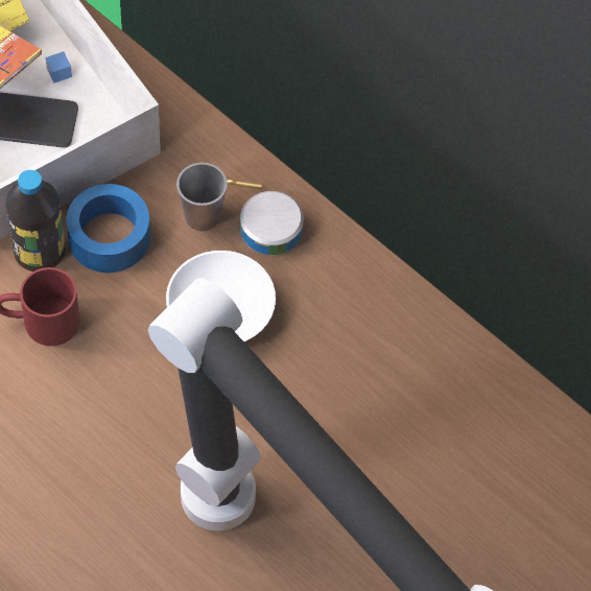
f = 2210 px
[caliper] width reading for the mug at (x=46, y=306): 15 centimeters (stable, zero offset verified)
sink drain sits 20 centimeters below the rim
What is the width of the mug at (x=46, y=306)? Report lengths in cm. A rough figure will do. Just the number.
15
